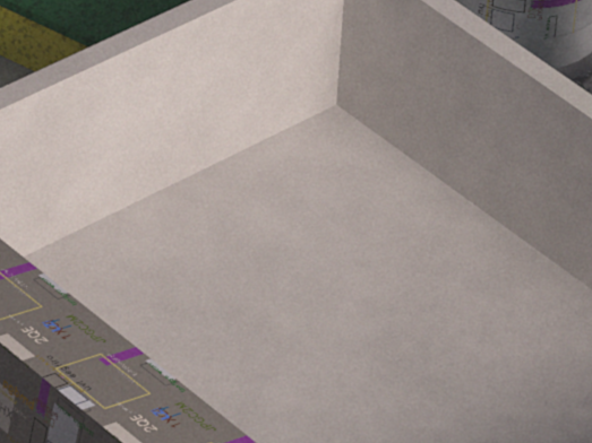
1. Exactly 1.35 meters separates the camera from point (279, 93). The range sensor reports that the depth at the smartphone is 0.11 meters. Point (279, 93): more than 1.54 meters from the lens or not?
Nope
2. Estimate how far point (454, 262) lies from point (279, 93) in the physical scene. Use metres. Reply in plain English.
Between point (279, 93) and point (454, 262), the distance is 0.08 meters.
